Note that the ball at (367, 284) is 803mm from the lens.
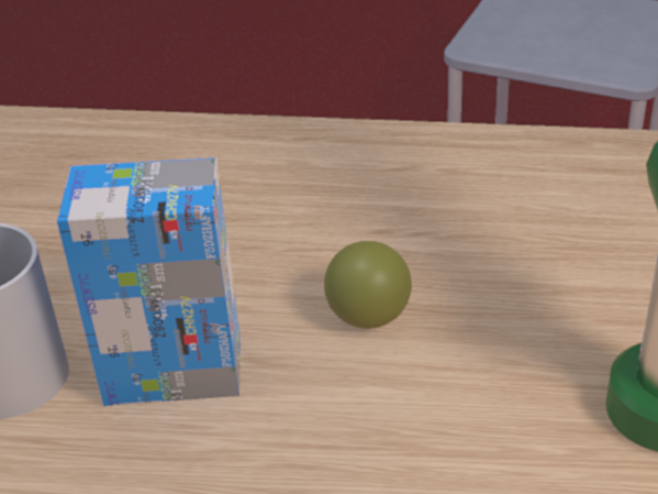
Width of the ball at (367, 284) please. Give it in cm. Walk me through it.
Depth = 80.3 cm (from the question)
Endpoints: (324, 284), (411, 284)
Apparent size = 411 - 324 = 87 px
Focal length ≈ 1080 px
Actual size = depth × apparent size / focal length = 80.3 × 87 / 1080 = 6.5 cm
